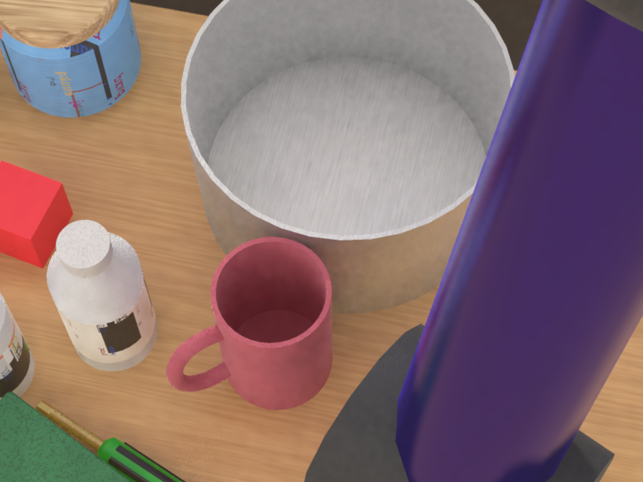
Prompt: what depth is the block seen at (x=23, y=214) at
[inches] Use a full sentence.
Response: Along the camera's viewing axis, the block seen at (x=23, y=214) is 36.4in out.

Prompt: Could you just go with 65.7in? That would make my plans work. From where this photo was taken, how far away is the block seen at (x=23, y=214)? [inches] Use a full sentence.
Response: Along the camera's viewing axis, the block seen at (x=23, y=214) is 36.4in out.

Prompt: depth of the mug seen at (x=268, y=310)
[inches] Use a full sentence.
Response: Measured from the camera, the mug seen at (x=268, y=310) is 36.8in away.

